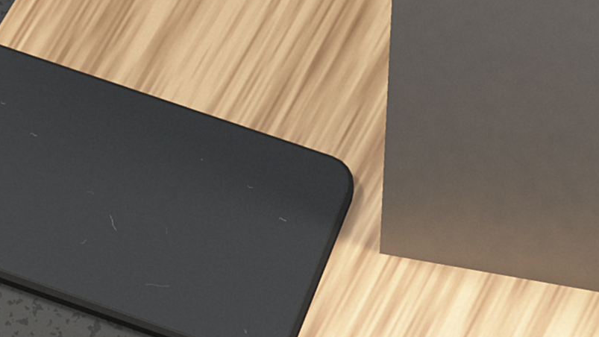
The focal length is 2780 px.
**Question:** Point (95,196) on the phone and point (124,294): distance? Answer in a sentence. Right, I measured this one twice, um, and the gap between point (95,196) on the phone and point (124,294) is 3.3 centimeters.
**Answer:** Going straight from point (95,196) on the phone to point (124,294) covers 3.3 centimeters.

